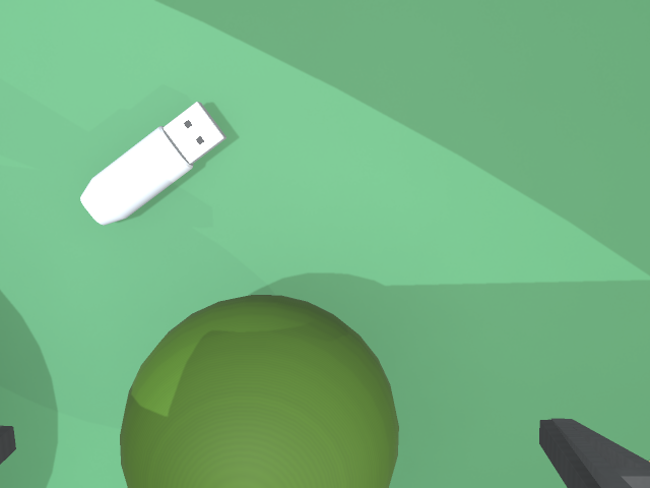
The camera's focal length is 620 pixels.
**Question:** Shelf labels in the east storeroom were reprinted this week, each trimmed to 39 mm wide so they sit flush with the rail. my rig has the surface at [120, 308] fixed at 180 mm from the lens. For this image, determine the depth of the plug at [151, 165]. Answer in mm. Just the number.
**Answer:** 163

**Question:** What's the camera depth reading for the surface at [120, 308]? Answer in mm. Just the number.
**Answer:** 180

